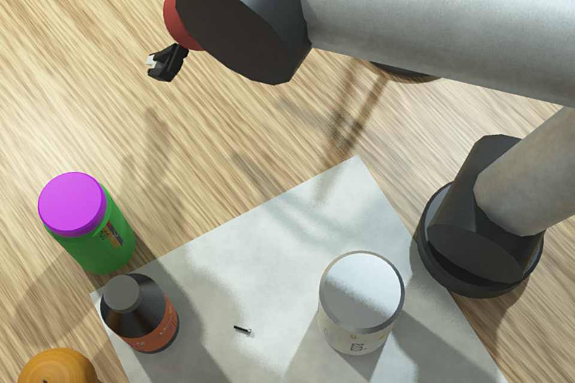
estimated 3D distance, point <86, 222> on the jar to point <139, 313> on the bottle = 0.093 m
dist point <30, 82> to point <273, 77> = 0.454 m
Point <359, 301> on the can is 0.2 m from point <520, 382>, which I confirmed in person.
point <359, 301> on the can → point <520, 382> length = 0.2 m
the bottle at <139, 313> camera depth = 0.627 m
